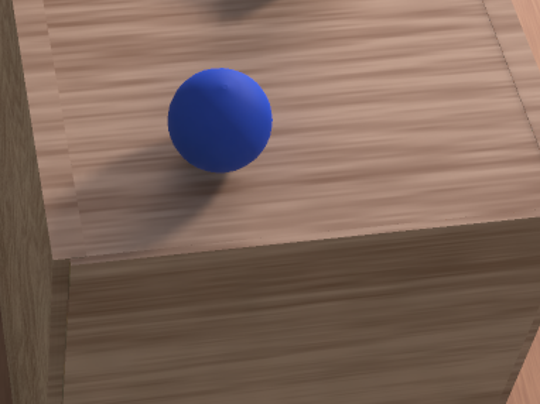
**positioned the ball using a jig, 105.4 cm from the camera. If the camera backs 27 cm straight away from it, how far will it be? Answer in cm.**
132.4 cm

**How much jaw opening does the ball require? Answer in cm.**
6.4 cm

